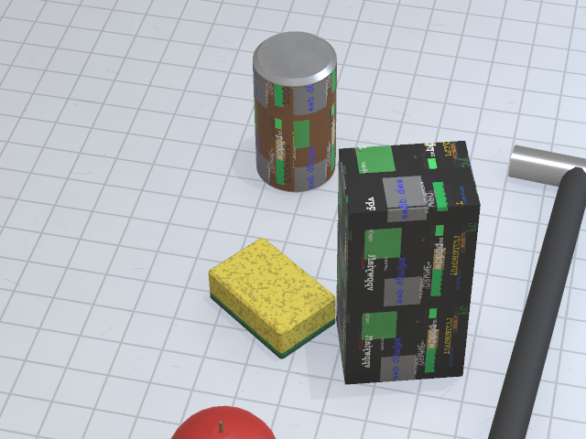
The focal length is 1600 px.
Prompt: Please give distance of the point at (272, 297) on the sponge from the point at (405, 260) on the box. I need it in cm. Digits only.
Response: 14.6

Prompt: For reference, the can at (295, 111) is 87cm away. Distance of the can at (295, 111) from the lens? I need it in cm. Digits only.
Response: 87

